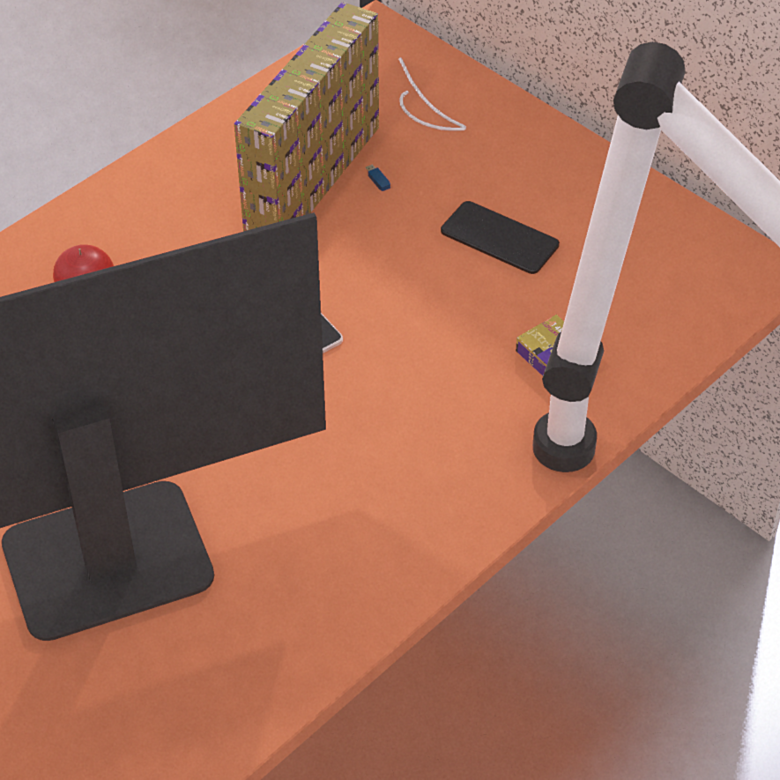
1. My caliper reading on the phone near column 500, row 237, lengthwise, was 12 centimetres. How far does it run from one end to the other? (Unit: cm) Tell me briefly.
12 centimetres.
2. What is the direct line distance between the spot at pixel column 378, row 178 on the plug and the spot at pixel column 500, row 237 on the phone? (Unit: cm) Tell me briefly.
Straight line: 16 centimetres.
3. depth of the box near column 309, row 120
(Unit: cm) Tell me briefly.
It's 187 centimetres away.
